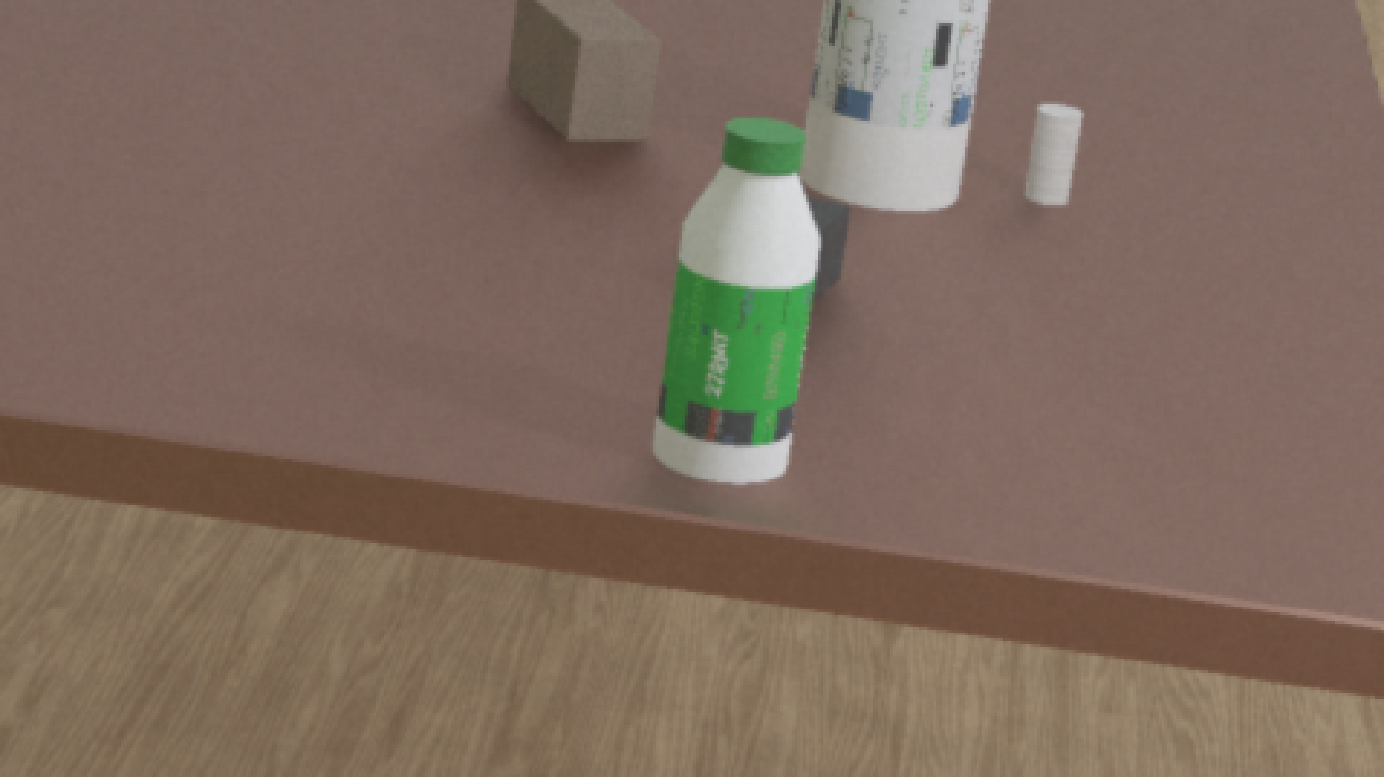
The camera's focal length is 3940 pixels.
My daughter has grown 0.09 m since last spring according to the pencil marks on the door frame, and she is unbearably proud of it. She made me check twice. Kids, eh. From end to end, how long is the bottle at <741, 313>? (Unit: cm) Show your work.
Distance from the camera ≈ 146.2 cm
Opposite edges: (716, 481), (767, 121)
Size in pixels = √((767 - 716)² + (481 - 121)²) = 364 px
Real size = distance from the camera × size in pixels / focal length = 146.2 × 364 / 3940 = 13.5 cm
